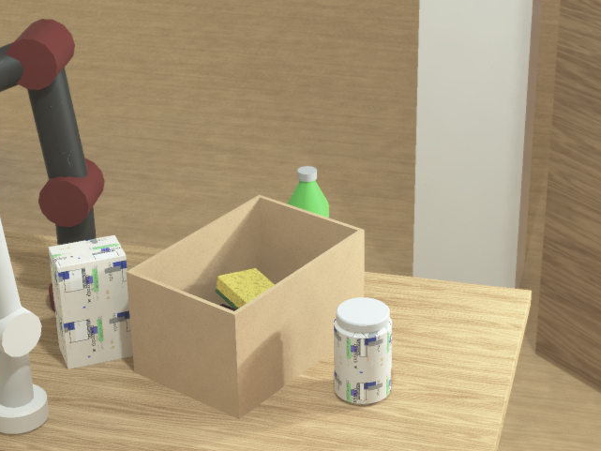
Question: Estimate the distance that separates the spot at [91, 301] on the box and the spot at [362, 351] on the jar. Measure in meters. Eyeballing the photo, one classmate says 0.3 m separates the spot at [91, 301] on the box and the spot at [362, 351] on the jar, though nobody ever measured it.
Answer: about 0.41 m

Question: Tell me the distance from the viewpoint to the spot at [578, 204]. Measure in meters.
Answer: about 3.58 m

